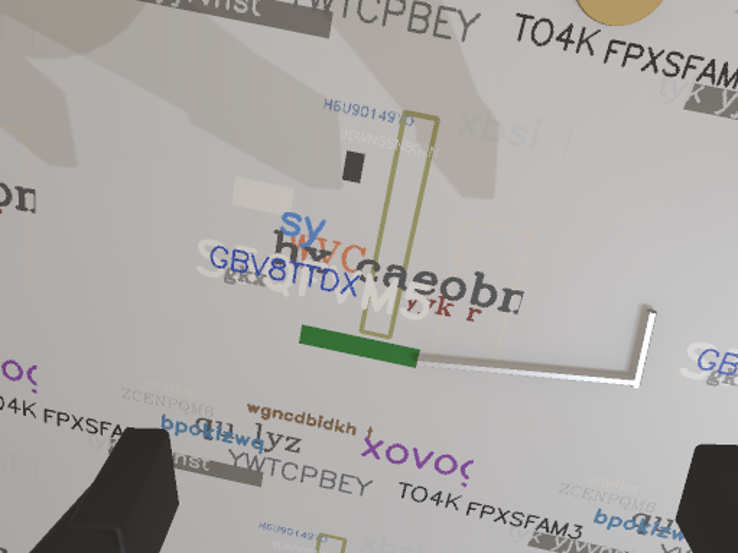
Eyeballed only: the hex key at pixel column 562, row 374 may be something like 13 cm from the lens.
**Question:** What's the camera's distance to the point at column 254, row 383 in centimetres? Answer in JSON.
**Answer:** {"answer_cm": 22.6}

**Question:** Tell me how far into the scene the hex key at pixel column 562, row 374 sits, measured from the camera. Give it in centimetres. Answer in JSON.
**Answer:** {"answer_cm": 20.9}

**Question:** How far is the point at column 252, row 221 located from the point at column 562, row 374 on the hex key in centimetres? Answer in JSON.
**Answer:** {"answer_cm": 11.2}

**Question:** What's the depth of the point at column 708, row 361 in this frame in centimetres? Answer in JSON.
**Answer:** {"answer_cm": 20.6}

